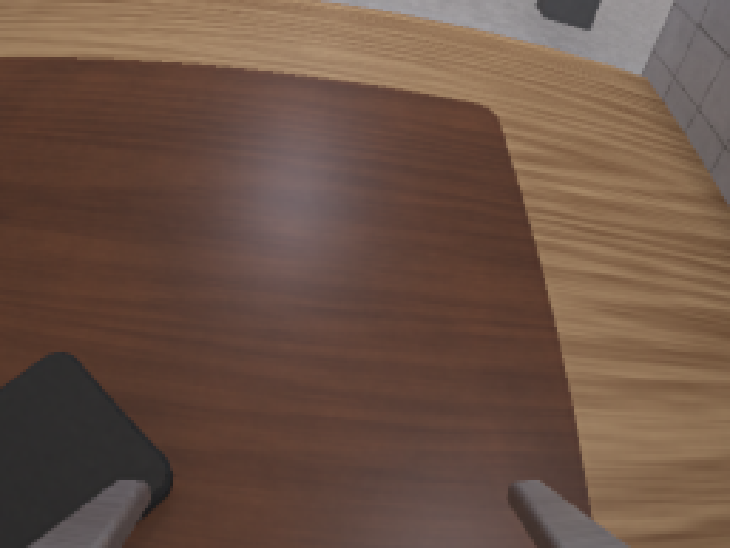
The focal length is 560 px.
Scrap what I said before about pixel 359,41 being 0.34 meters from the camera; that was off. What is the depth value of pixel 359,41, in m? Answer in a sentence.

The camera sees pixel 359,41 at a depth of 0.423 meters.

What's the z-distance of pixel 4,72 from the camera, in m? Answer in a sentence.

Pixel 4,72 sits 0.326 meters from the camera.

